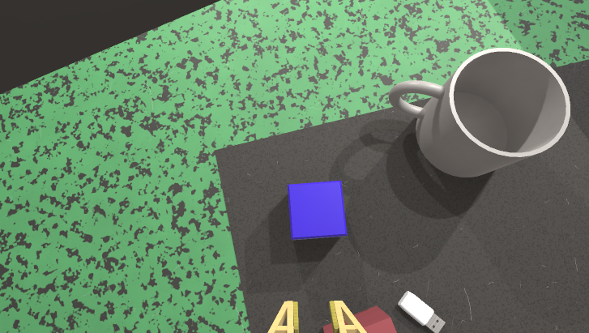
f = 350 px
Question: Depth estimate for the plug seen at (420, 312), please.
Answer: 294 mm

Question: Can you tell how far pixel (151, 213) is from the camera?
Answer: 324 mm

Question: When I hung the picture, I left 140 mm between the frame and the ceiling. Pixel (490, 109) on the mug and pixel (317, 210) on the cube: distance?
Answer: 195 mm

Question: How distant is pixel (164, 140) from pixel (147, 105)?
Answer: 41 mm

